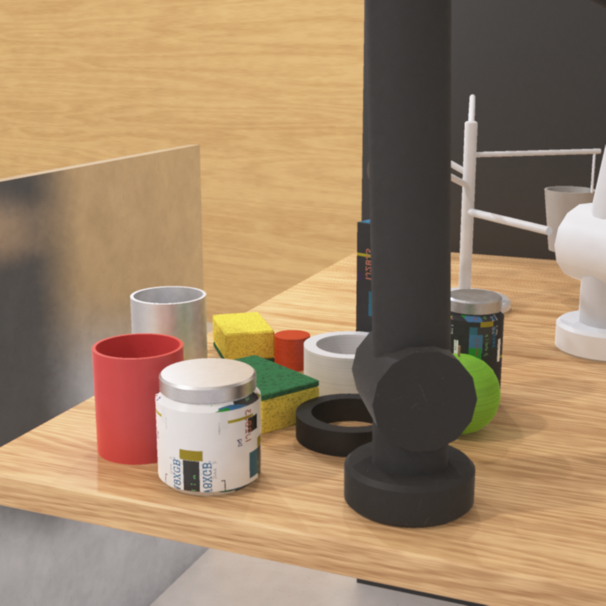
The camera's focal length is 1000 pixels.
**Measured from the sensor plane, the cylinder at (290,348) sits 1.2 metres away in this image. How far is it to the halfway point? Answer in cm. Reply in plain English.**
It works out to 60 cm.

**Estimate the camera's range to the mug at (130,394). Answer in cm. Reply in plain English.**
The mug at (130,394) sits 92.1 cm from the camera.

